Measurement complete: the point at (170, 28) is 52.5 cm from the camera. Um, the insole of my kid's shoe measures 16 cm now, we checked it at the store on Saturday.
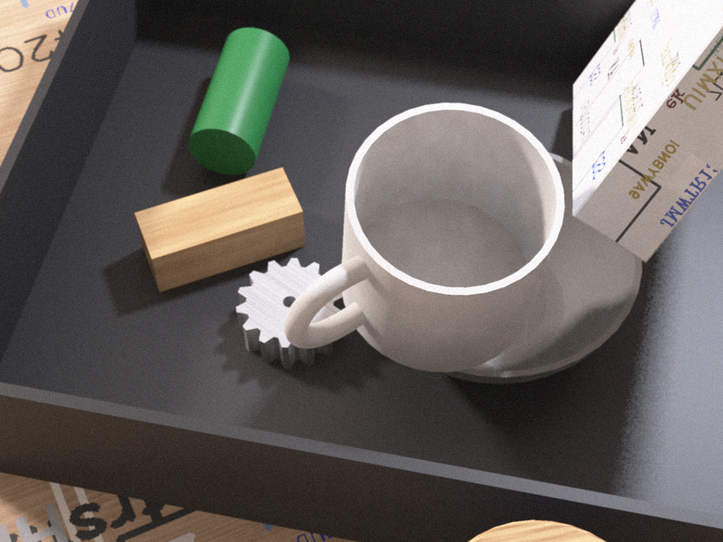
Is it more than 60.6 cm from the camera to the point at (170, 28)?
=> No
